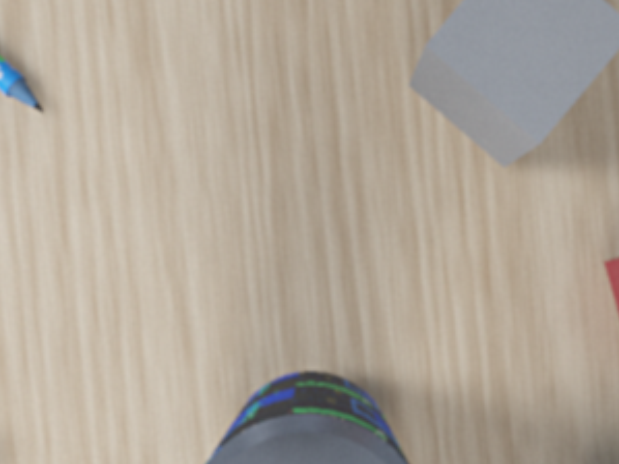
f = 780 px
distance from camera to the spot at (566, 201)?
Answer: 323 millimeters.
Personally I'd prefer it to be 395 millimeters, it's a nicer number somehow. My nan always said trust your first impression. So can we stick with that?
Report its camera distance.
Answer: 323 millimeters.
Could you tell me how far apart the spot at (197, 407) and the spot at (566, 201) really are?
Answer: 174 millimeters.
